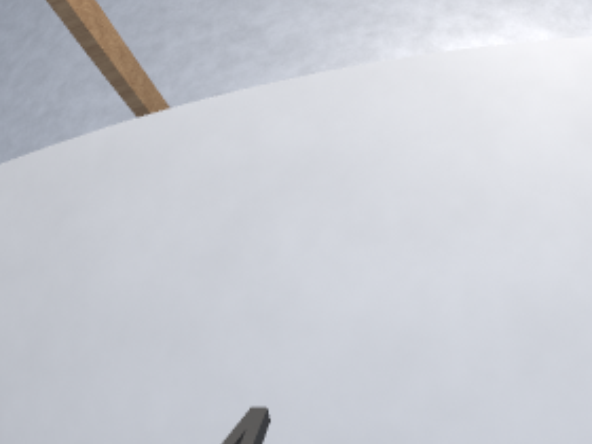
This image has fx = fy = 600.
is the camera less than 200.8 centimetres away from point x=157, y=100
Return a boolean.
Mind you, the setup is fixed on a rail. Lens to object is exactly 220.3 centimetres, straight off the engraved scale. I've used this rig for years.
False.
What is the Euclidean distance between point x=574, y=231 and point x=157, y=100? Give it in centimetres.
192.6 centimetres.
